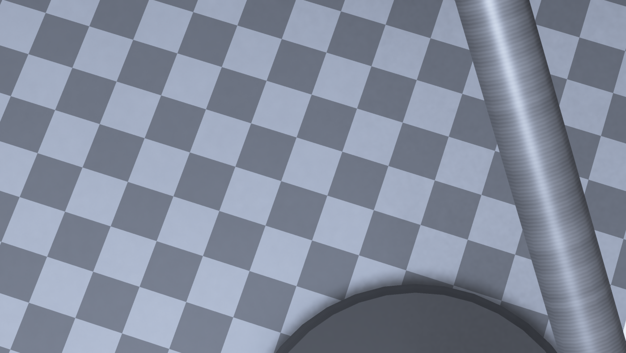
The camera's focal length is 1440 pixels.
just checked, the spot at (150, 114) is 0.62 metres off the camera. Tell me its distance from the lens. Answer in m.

0.62

